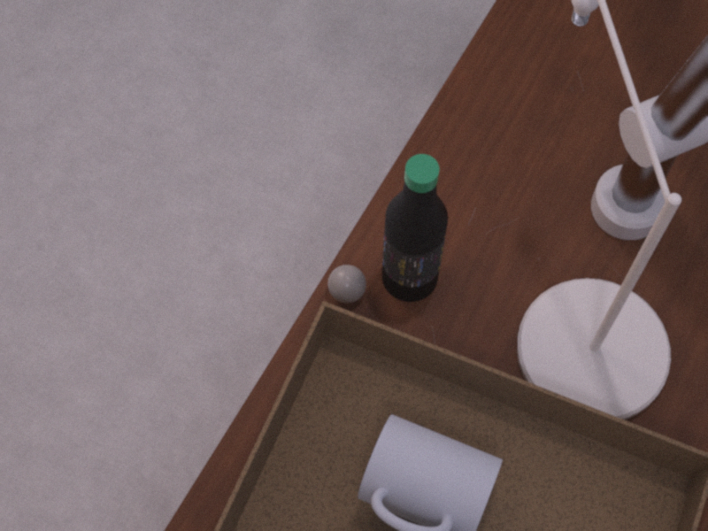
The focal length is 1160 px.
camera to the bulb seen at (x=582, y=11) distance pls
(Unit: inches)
Roughly 36.7 inches.
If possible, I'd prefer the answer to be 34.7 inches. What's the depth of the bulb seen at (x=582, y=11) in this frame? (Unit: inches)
The bulb seen at (x=582, y=11) sits about 36.7 inches away.
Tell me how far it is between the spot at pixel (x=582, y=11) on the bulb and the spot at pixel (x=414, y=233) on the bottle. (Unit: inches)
Somewhere around 10.4 inches.
